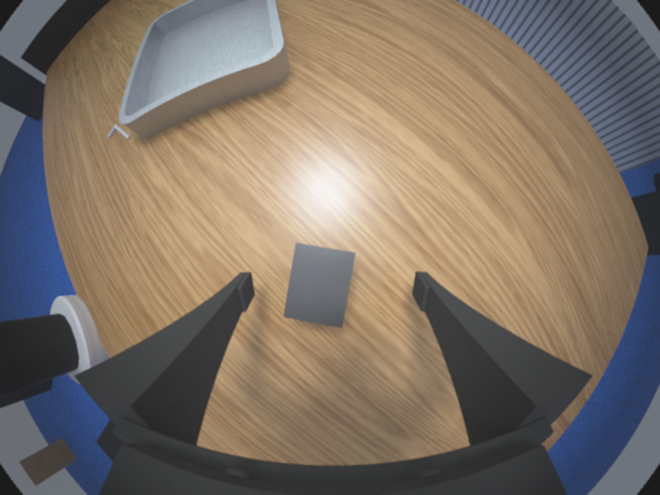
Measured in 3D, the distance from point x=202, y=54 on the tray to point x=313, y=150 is 0.158 meters.
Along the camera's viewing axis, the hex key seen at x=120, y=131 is 0.151 meters out.
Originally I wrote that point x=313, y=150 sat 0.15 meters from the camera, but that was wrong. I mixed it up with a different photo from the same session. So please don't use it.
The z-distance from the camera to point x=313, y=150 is 0.144 meters.
